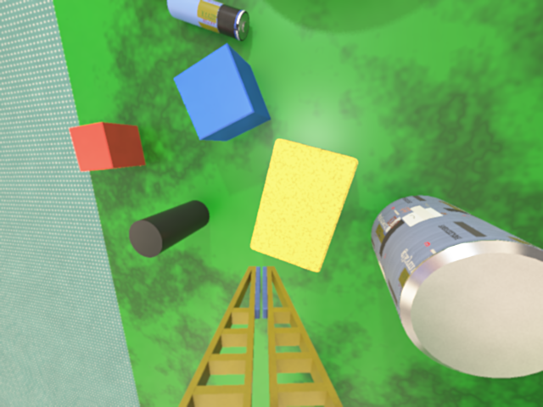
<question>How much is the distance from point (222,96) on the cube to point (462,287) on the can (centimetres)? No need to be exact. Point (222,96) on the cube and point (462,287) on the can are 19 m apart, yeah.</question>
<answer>I think there's been a mix-up: it looks like 19 cm, not 19 m.</answer>
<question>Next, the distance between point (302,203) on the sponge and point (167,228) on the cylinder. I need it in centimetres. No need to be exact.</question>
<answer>Around 12 cm.</answer>
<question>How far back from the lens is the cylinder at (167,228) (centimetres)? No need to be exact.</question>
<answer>Roughly 20 cm from the viewpoint.</answer>
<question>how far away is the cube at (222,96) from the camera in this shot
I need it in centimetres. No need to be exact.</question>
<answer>Close to 17 cm.</answer>
